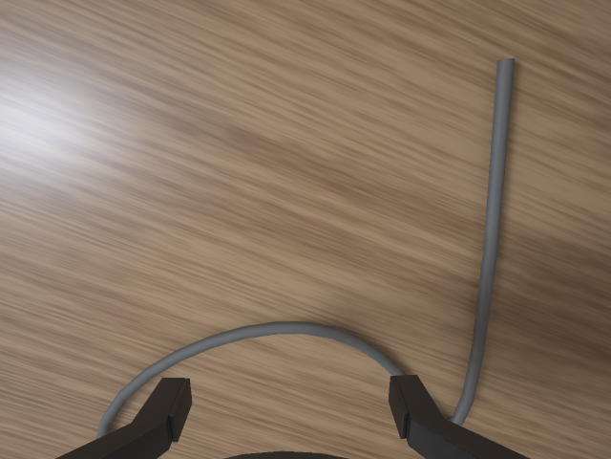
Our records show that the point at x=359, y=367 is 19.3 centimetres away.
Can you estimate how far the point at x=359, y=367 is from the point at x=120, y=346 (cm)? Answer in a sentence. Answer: I get 12.9 centimetres.
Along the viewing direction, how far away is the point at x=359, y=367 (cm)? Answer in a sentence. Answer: You said it's 19.3 centimetres.
